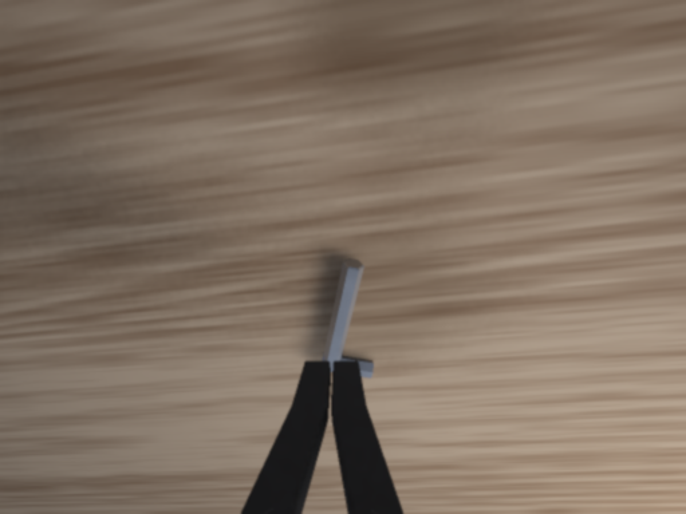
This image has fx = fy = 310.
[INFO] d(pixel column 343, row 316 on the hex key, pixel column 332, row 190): 0.061 m
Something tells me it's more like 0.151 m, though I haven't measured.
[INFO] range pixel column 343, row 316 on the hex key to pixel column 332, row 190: 0.061 m
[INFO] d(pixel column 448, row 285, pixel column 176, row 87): 0.138 m
